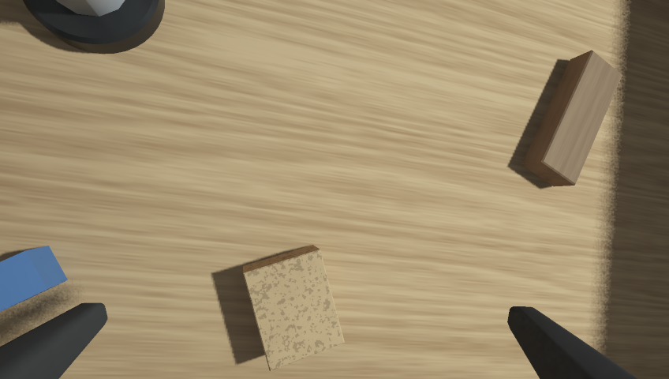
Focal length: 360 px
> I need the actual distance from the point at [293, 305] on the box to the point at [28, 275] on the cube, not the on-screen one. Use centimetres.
17.2 cm
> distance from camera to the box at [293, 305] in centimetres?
26.6 cm
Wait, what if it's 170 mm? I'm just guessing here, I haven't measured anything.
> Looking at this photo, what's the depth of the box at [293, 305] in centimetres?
26.6 cm
